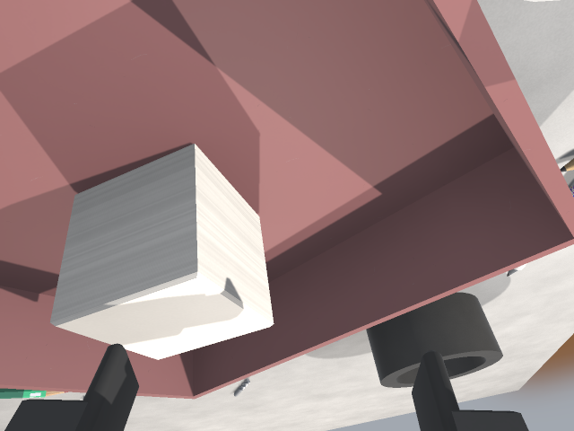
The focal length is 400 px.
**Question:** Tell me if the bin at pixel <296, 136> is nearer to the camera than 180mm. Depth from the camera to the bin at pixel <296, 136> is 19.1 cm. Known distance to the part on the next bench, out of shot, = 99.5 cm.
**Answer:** No

